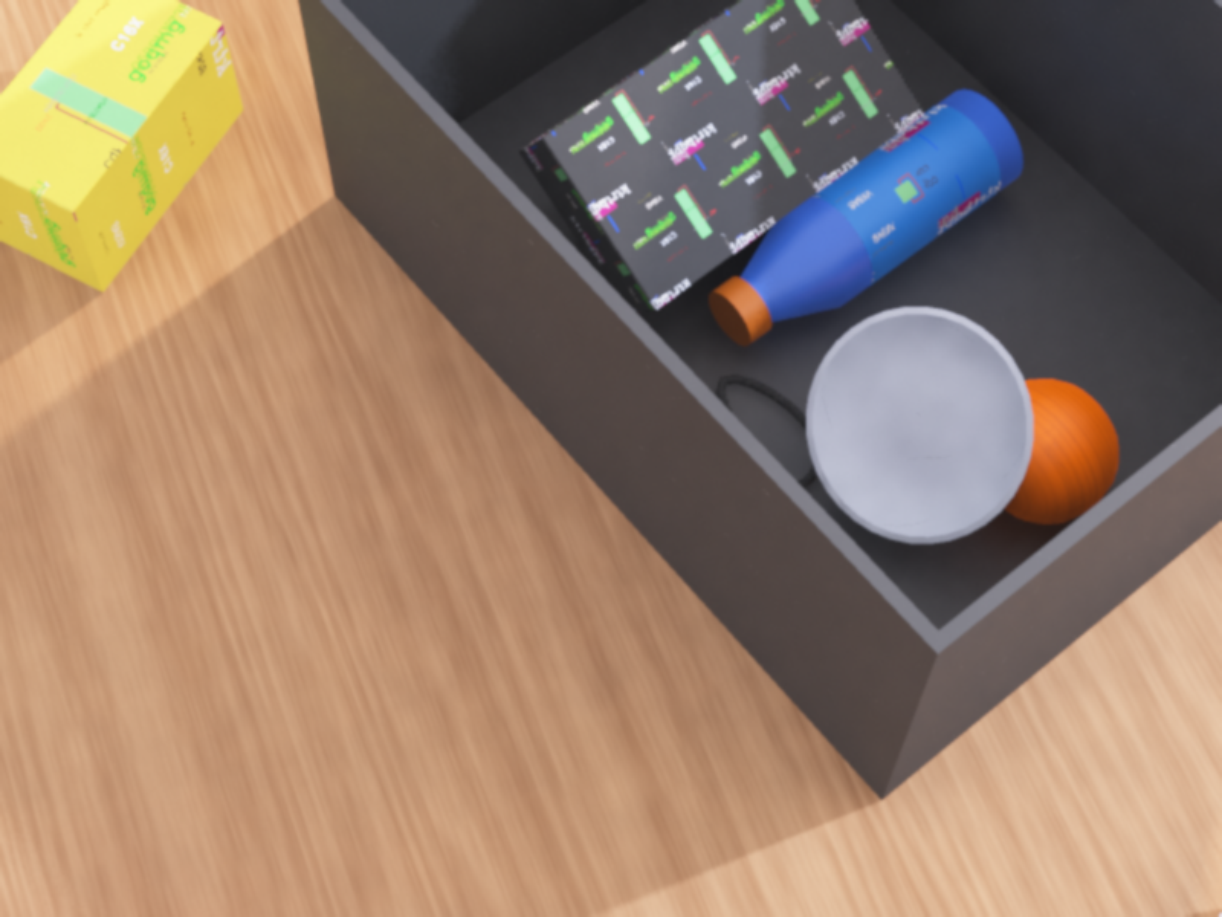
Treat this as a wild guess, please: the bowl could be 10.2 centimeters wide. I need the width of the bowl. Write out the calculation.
Distance from the camera ≈ 95.5 cm
Endpoints: (807, 425), (1033, 425)
Size in pixels = 1033 − 807 = 226 px
Focal length ≈ 2180 px
True size = distance from the camera × size in pixels ÷ focal length = 95.5 × 226 ÷ 2180 = 9.9 cm
